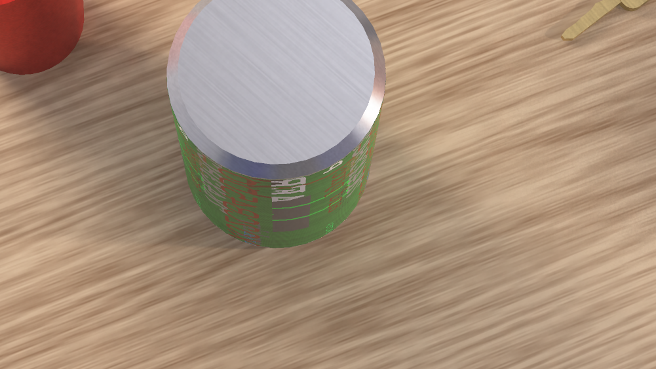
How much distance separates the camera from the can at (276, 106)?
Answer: 52.3 centimetres
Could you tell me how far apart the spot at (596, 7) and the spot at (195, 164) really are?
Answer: 19.7 centimetres
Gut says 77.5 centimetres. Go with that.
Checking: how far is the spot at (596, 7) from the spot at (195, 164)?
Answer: 19.7 centimetres
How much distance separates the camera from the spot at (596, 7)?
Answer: 65.1 centimetres
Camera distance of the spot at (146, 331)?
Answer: 61.3 centimetres
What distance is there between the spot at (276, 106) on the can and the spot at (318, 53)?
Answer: 2.3 centimetres
